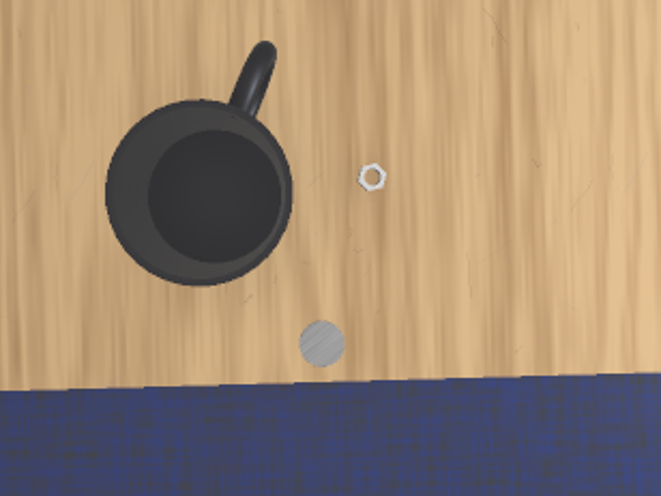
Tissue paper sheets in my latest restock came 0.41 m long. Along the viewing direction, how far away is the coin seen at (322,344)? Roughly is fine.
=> Its depth is about 0.36 m.
